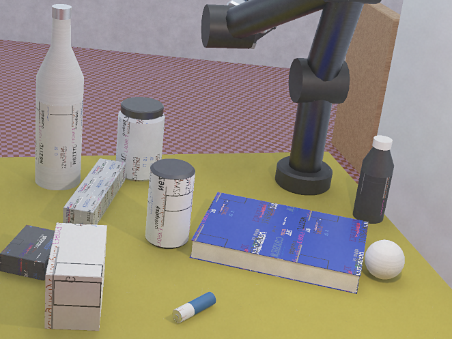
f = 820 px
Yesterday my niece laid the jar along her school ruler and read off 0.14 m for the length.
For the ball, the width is 0.052 m.
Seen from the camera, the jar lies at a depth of 1.328 m.
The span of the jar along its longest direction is 0.14 m.
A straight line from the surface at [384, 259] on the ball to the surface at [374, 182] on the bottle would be 0.181 m long.
